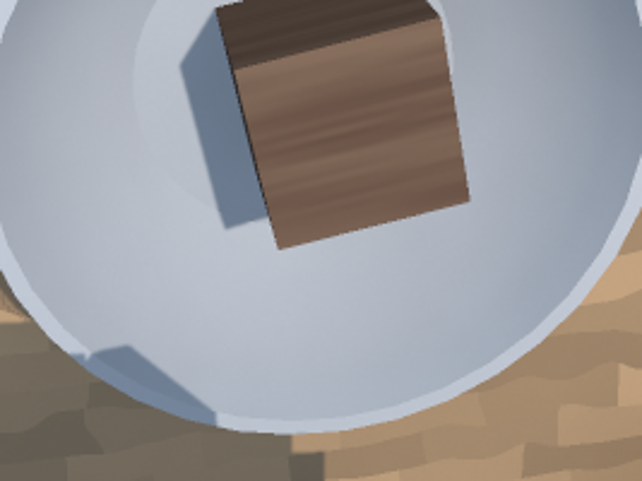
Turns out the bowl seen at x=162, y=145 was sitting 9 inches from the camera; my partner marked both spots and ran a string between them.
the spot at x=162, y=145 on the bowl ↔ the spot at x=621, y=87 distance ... 3 inches
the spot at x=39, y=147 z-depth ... 8 inches
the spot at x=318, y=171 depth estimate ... 8 inches
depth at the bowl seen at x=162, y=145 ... 9 inches
